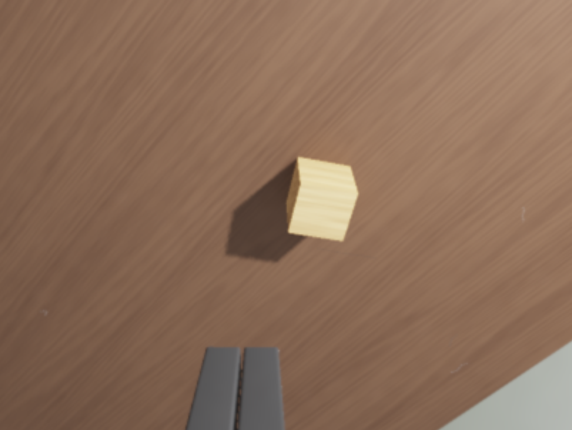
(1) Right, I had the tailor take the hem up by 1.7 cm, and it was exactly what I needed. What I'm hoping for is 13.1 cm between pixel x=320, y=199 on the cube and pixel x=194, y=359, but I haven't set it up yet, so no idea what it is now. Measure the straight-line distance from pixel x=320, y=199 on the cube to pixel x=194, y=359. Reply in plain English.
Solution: 14.1 cm
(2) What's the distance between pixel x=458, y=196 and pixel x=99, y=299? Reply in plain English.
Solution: The distance is about 19.5 cm.
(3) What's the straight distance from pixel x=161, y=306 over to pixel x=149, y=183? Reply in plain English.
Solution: roughly 7.6 cm
